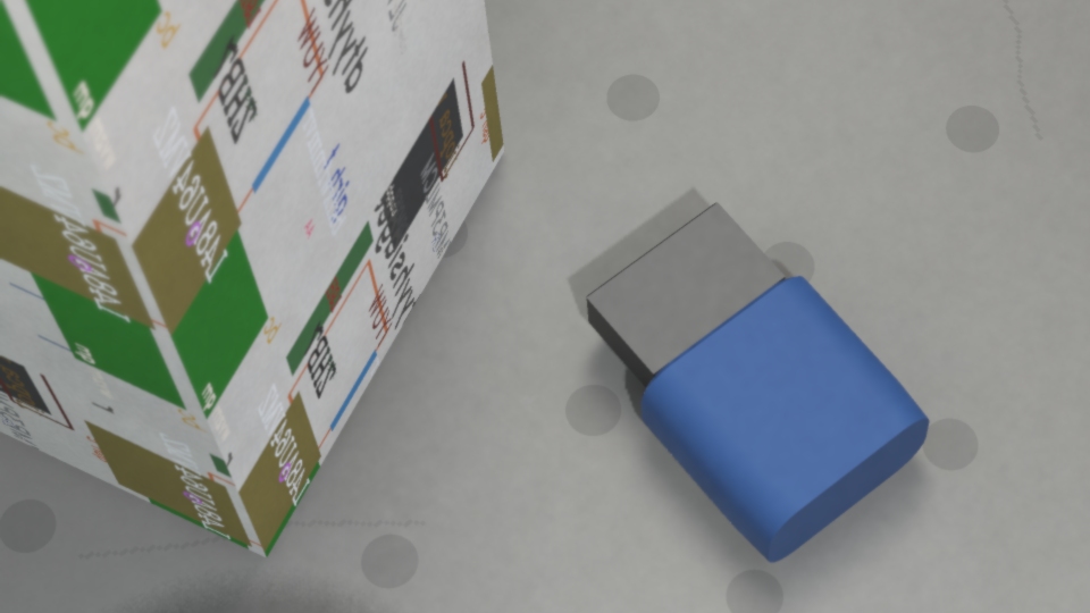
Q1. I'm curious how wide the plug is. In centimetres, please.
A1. about 2.7 centimeters

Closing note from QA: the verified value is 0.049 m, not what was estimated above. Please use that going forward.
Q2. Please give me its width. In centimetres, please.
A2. 4.9 centimeters

